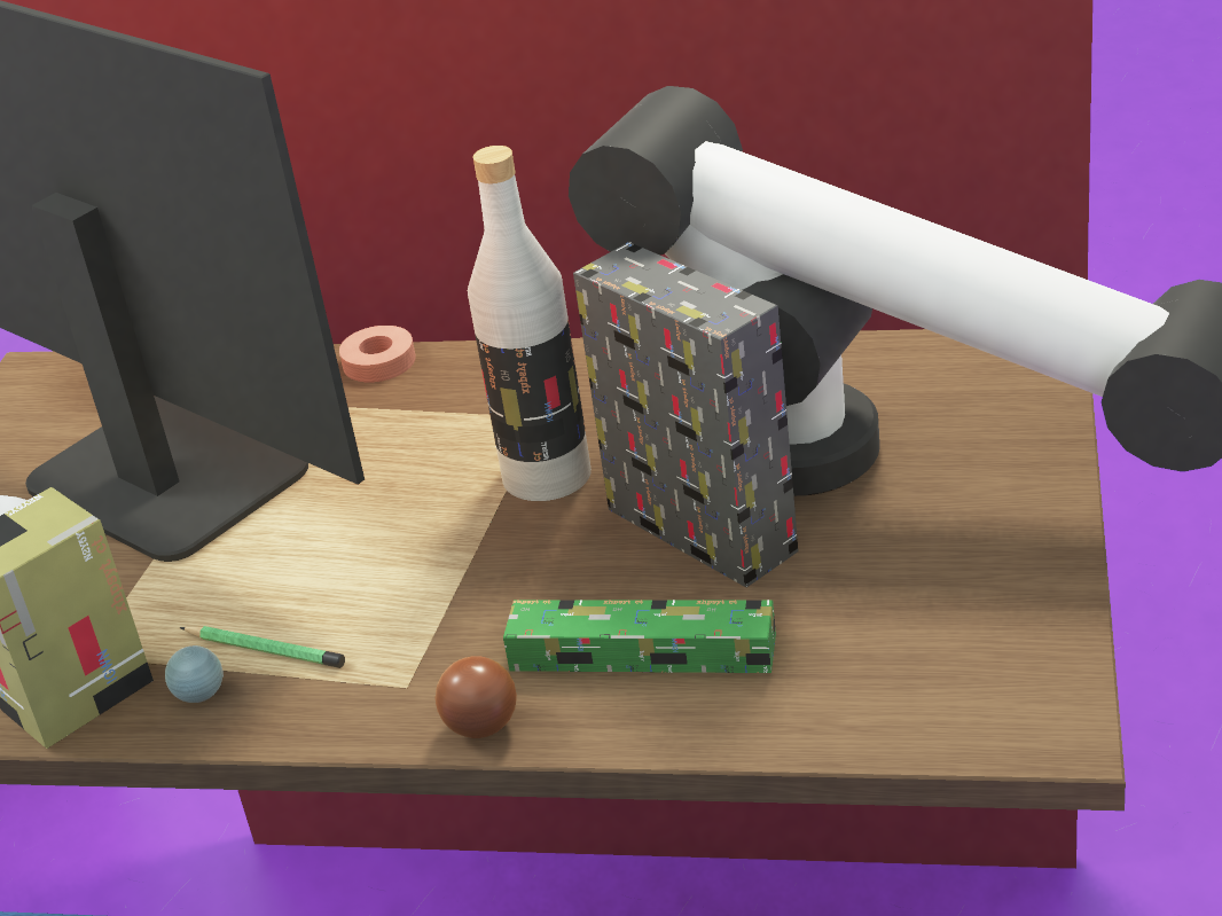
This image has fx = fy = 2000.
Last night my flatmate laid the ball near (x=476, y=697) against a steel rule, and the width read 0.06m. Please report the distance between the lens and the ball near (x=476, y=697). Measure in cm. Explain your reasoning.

Real size = 6.0 cm (given)
Edge pixels: (447, 668), (504, 725)
Size in pixels = √((504 - 447)² + (725 - 668)²) = 81 px
Distance from the camera = focal length × real size / size in pixels = 2000 × 6.0 / 81 = 148.1 cm
